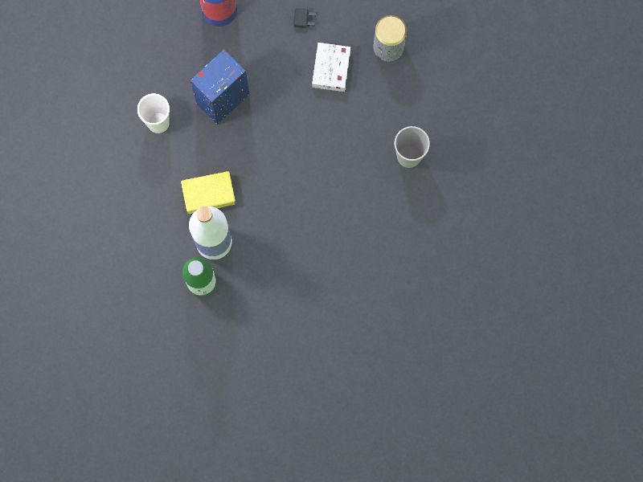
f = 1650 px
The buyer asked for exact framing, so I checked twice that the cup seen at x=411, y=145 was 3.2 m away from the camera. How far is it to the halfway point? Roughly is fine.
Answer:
That comes to 1.6 m.
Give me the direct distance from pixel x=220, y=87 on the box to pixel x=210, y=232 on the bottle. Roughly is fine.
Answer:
Straight line: 0.3 m.
